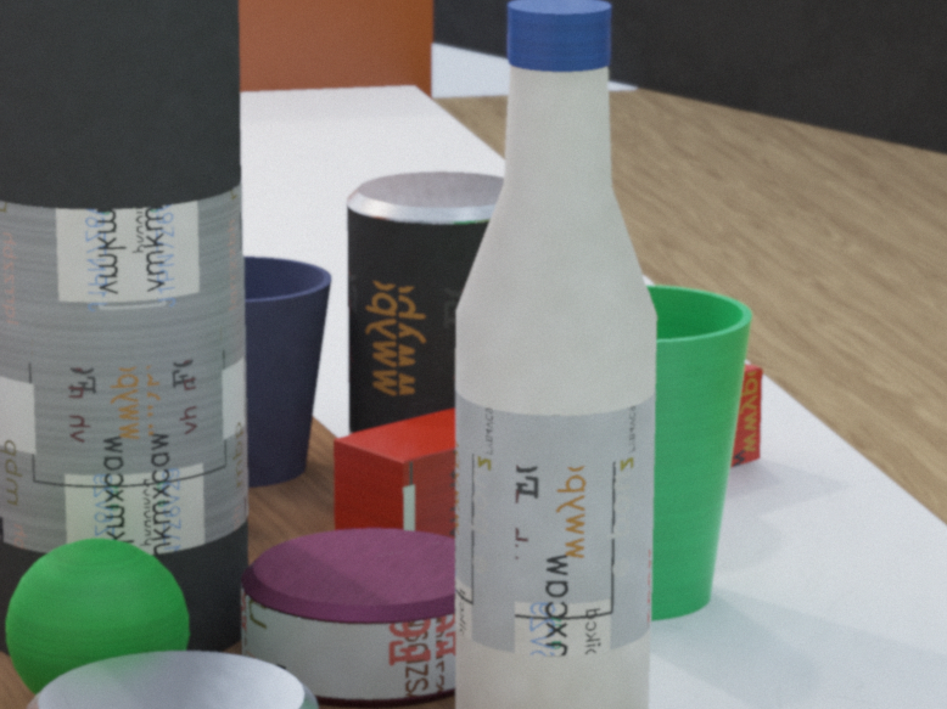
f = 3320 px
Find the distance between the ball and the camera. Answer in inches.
Roughly 39.9 inches.
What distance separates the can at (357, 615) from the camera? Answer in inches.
That's 41.2 inches.
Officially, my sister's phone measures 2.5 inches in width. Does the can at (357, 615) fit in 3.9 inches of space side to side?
Yes
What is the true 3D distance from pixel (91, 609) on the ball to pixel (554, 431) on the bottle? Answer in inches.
Straight line: 6.2 inches.
